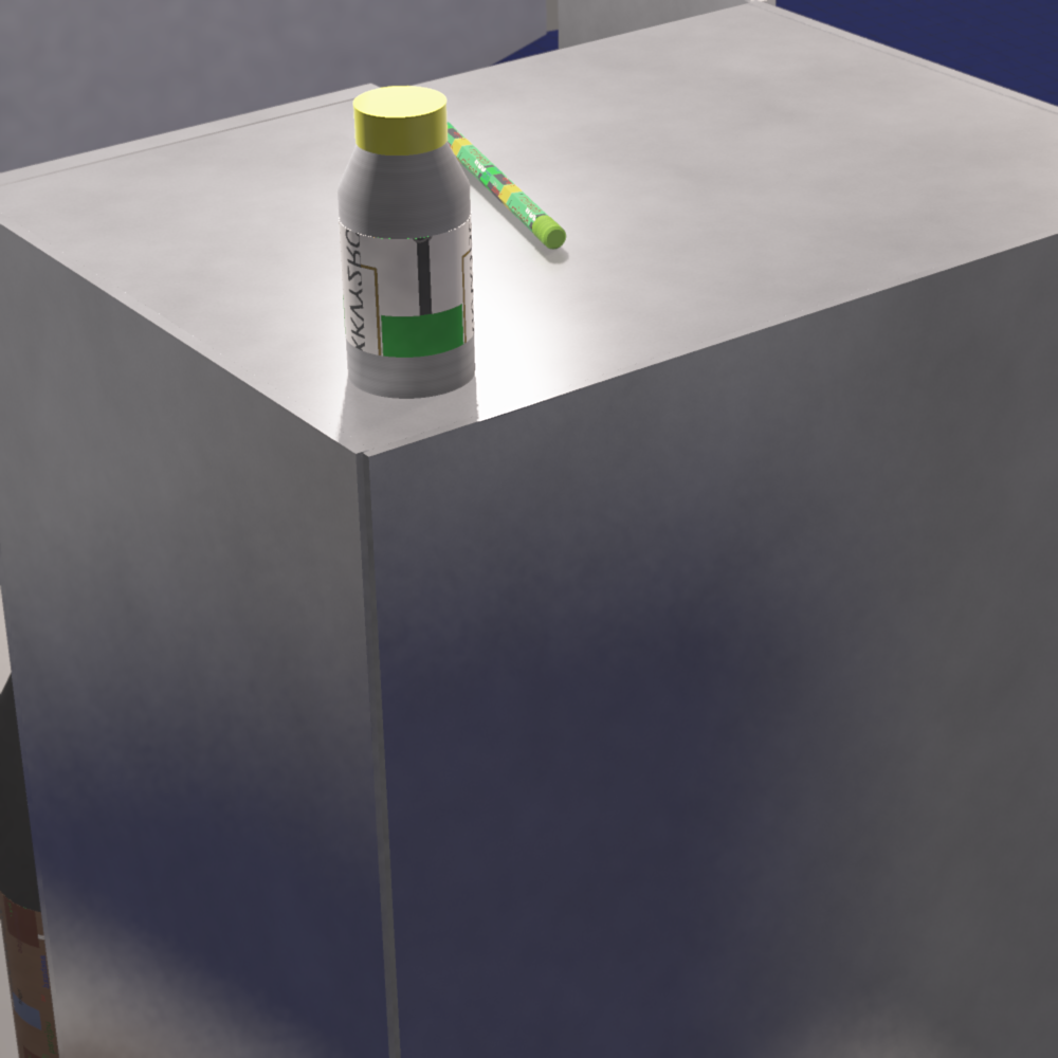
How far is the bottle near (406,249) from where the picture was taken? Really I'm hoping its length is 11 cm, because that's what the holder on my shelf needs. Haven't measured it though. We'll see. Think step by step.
Actual size ≈ 10.2 cm
Opposite edges: (399, 86), (413, 398)
Size in the image = √((413 − 399)² + (398 − 86)²) = 312 px
Focal length ≈ 2760 px
Depth = focal length × actual size / size in the image = 2760 × 10.2 / 312 = 90.2 cm
